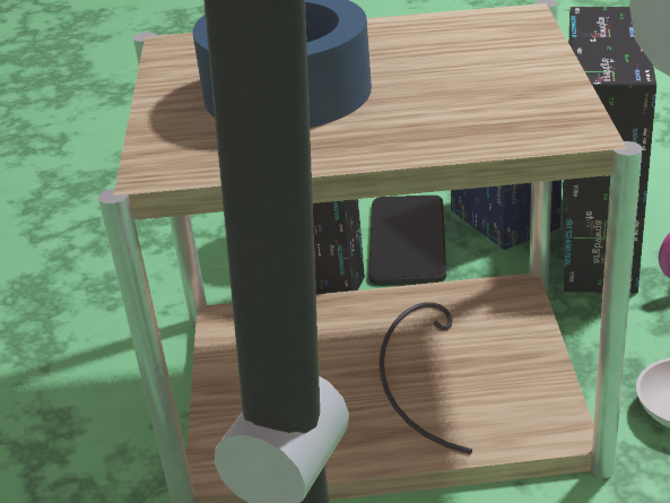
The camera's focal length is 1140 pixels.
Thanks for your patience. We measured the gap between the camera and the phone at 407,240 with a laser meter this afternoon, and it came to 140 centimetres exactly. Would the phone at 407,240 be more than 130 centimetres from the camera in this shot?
yep
